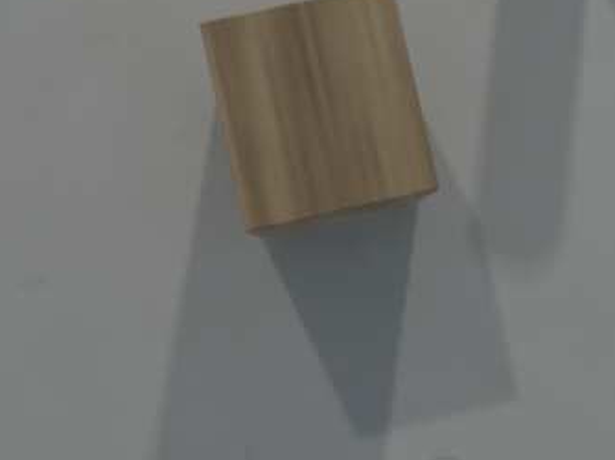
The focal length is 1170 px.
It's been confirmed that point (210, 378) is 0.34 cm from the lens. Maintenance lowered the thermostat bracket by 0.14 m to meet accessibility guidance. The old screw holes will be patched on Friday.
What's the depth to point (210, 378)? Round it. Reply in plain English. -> 0.34 cm can't be right. It looks like about 0.34 m.
